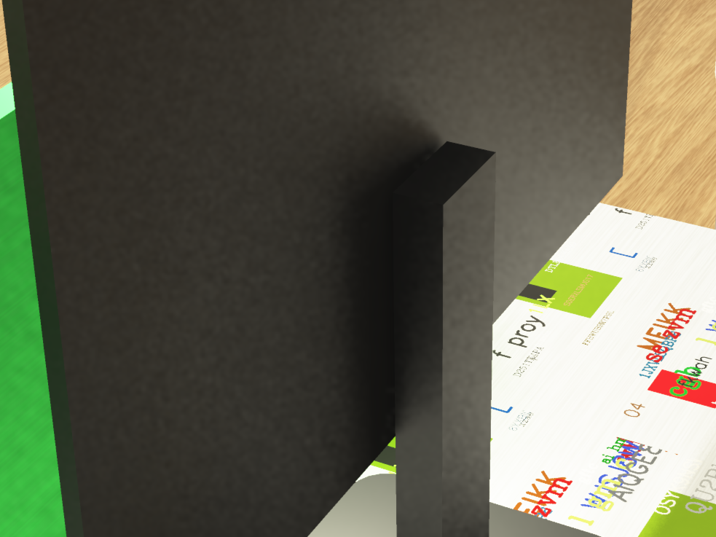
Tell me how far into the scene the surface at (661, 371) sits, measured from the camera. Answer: About 1256 millimeters
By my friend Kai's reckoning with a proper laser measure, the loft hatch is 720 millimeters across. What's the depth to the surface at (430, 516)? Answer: About 966 millimeters
